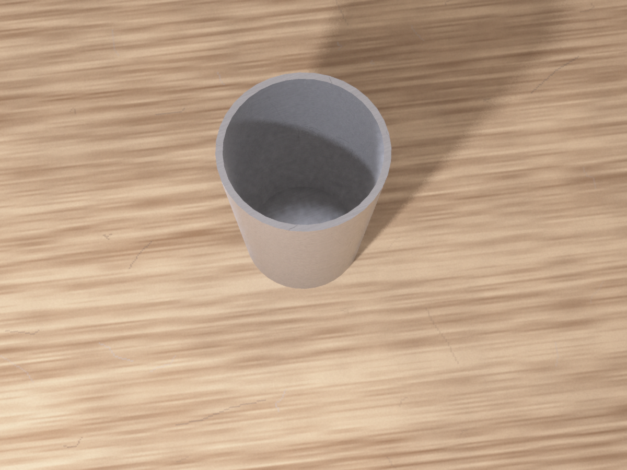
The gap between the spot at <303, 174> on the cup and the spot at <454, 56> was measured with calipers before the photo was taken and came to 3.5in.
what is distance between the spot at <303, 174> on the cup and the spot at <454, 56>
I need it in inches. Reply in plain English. The answer is 3.5in.
